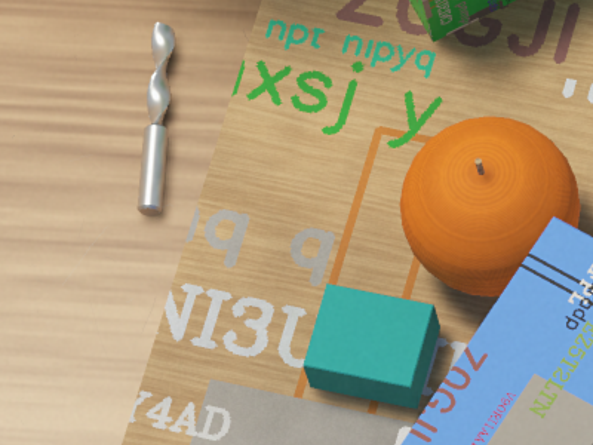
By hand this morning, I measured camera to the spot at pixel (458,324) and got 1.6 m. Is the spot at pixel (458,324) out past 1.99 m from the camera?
No.

